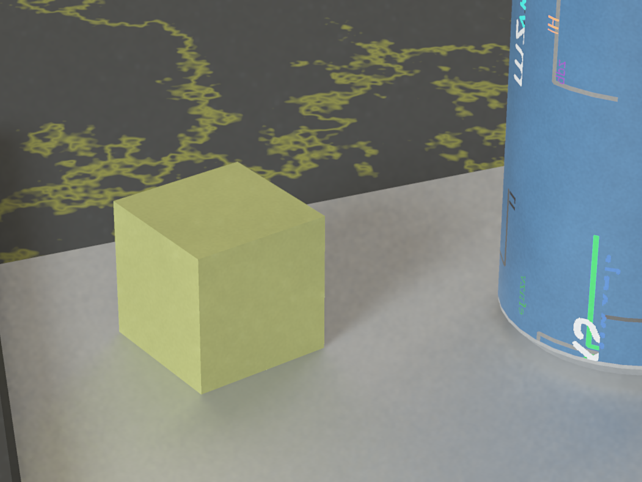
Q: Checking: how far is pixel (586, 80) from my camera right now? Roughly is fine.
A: 19 inches
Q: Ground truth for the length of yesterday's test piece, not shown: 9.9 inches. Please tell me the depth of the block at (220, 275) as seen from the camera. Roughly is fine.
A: 20 inches
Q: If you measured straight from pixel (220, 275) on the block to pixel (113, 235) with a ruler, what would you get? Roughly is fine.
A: 3 inches
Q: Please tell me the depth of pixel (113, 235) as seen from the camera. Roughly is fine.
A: 23 inches
